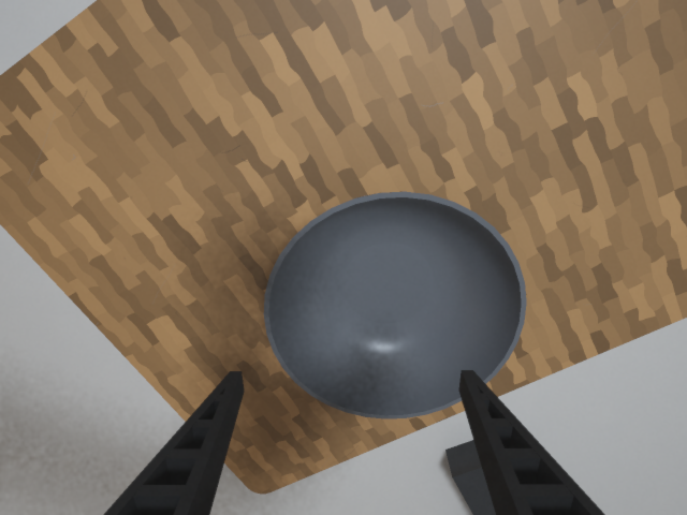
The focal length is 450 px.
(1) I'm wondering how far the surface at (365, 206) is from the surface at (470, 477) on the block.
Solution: ~23.3 centimetres
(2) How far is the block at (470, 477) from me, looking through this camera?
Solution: ~34.3 centimetres
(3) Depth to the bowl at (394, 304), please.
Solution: ~30.8 centimetres
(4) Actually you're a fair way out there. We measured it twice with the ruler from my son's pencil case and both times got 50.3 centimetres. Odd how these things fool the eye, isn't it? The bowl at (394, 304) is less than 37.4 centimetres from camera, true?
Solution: nope
